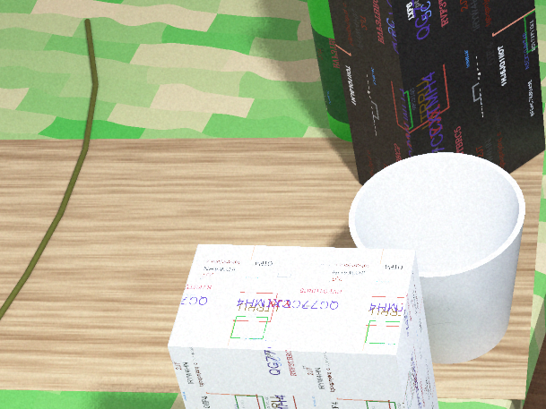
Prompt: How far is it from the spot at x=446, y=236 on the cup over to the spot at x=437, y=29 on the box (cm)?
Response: 11.6 cm

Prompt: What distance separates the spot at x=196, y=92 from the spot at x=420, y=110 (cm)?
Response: 22.1 cm

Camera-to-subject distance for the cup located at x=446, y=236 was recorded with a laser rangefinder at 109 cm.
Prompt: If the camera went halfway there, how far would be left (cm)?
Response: 54.5 cm

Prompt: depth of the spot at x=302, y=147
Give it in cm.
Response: 121.6 cm

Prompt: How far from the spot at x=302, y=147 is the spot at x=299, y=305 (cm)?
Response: 36.7 cm

